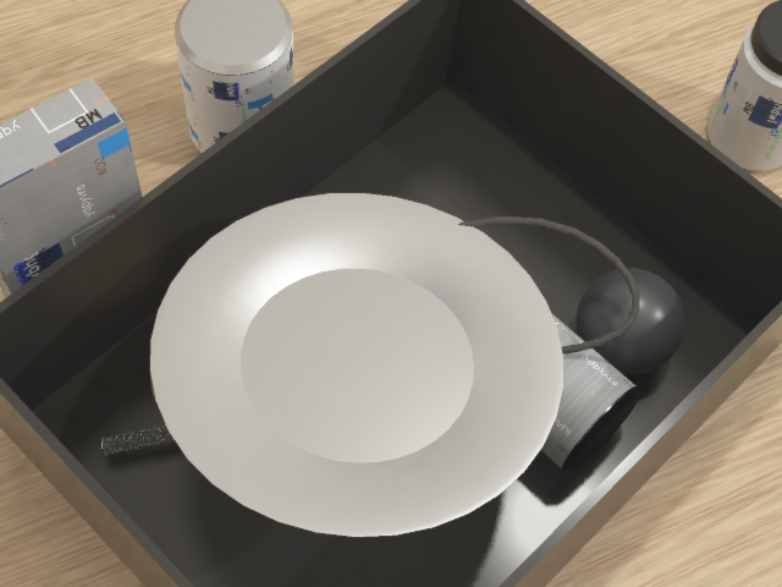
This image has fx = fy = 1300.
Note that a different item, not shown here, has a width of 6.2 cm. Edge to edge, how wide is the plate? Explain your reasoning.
Distance from the camera ≈ 71.2 cm
Edges: (150, 365), (562, 365)
Apparent size = 562 − 150 = 412 px
Physical size = distance from the camera × apparent size / focal length = 71.2 × 412 / 1300 = 22.6 cm
